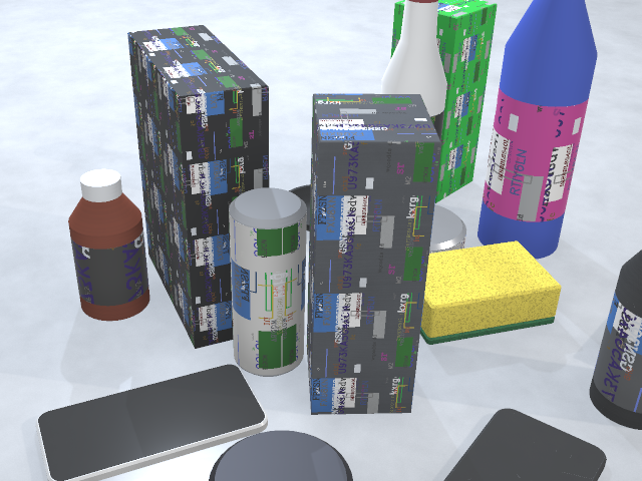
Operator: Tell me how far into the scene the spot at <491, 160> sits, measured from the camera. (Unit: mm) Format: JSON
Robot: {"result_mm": 739}
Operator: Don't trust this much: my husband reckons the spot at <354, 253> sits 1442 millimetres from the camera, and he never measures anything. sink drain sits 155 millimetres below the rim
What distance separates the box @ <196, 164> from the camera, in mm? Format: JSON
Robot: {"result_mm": 553}
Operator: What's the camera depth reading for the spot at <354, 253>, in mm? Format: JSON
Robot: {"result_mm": 505}
